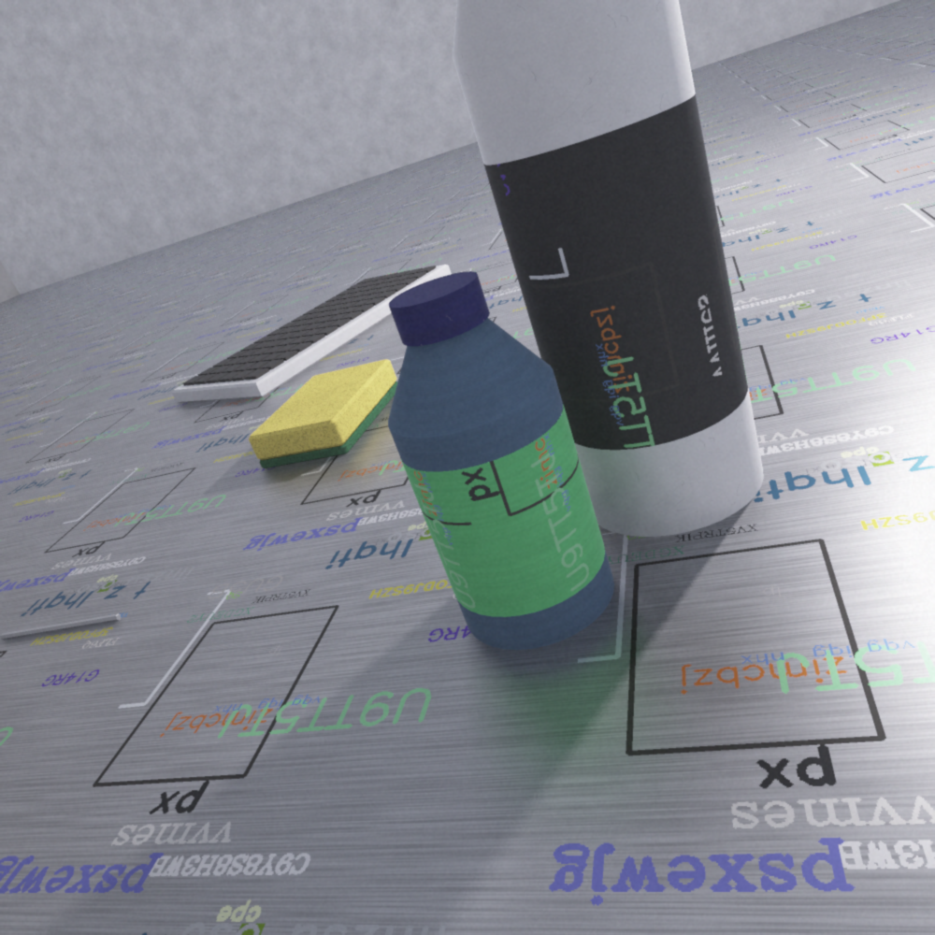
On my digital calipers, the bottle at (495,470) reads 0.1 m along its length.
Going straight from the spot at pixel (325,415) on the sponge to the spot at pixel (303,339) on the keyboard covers 0.212 m.
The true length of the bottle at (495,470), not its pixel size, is 0.1 m.
